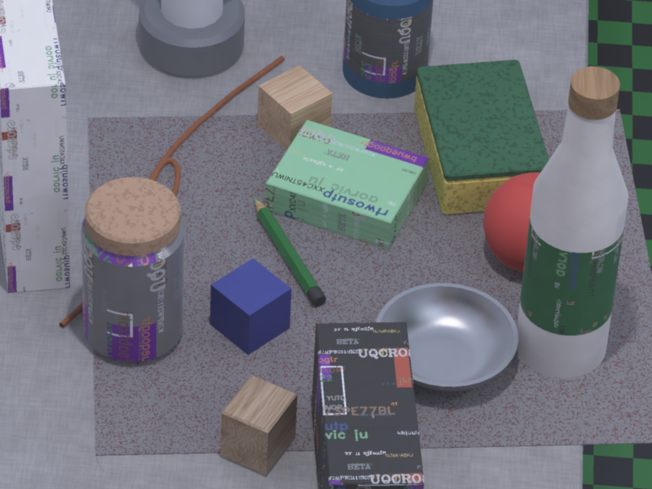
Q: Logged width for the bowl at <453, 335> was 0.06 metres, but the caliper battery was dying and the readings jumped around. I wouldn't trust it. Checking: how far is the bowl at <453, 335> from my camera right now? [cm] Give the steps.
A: Real size ≈ 6.9 cm
Edges: (410, 357), (500, 303)
Size in the image = √((500 - 410)² + (357 - 303)²) = 105 px
Focal length ≈ 3250 px
Depth = focal length × real size / size in the image = 3250 × 6.9 / 105 = 213.6 cm
